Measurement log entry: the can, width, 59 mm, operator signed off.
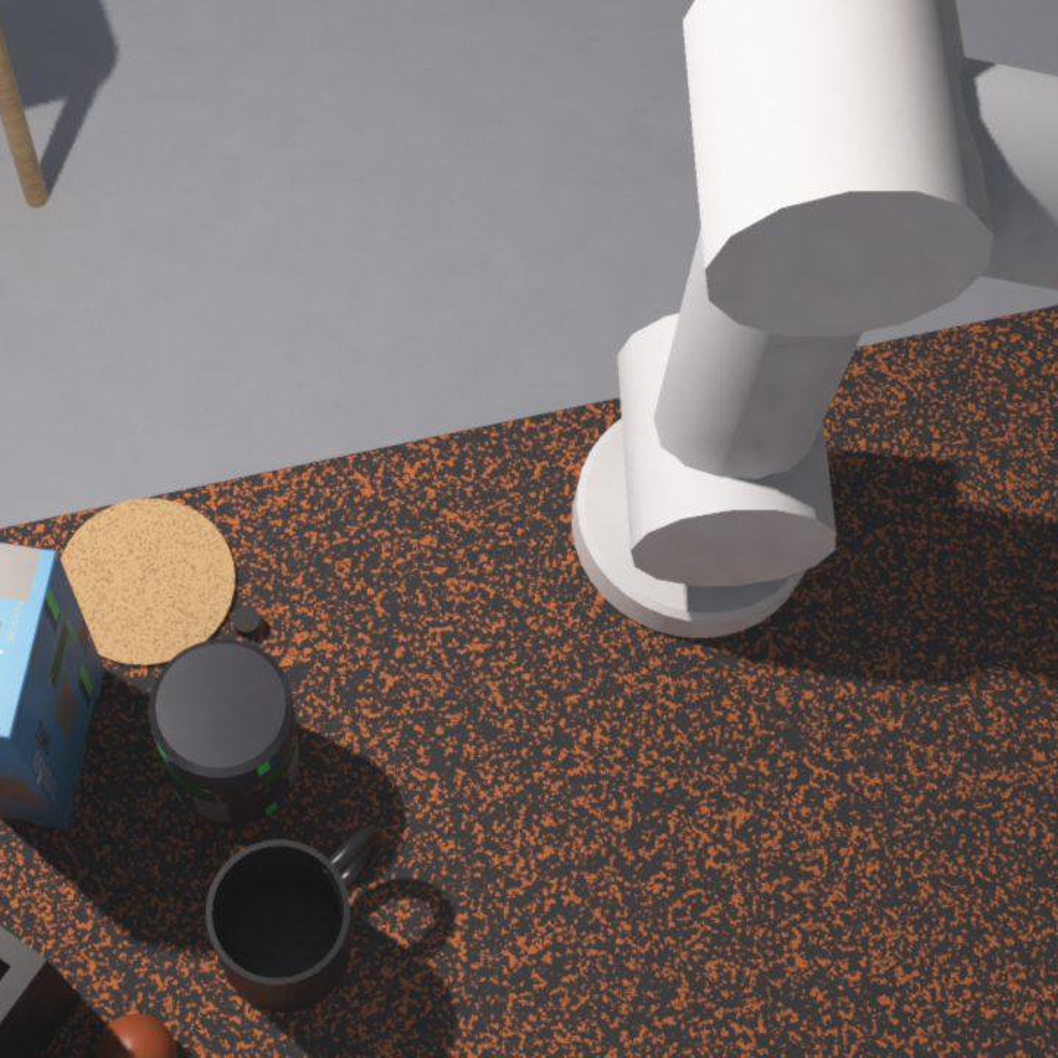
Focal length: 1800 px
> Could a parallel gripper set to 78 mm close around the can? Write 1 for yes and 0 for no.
1
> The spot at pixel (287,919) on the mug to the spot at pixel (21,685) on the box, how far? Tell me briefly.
It comes to 191 mm.
